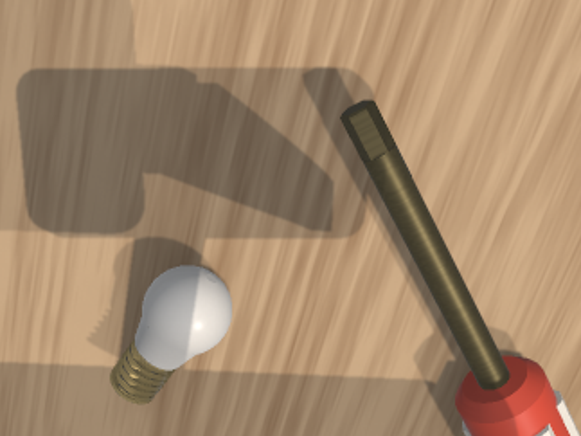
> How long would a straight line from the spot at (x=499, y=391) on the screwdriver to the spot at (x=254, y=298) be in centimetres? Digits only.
5.9
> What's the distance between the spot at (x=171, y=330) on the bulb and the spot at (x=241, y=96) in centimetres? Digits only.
5.1
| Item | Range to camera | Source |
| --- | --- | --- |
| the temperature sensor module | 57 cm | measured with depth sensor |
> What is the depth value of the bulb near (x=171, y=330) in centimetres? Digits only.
15.3
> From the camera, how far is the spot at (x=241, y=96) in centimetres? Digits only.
15.3
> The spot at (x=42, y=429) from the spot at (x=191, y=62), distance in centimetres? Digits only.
10.3
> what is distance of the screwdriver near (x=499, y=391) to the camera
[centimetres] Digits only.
16
